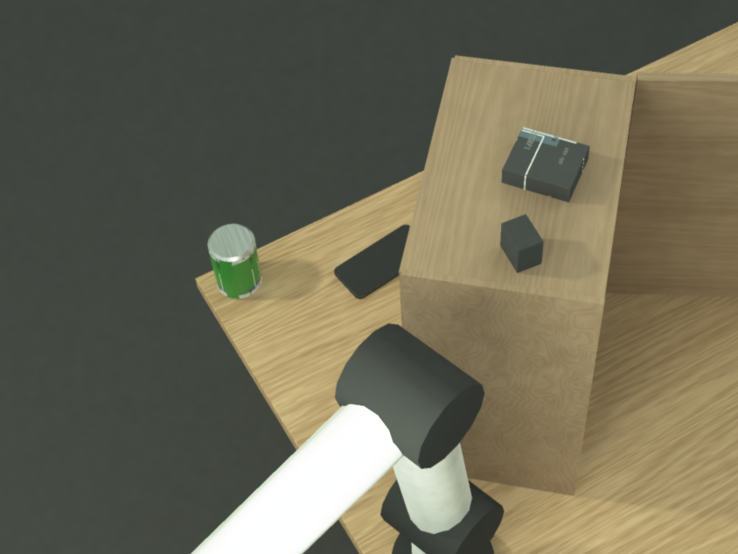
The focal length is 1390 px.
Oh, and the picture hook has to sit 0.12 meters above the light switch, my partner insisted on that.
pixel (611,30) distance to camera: 3.69 meters
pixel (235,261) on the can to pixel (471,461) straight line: 0.48 meters
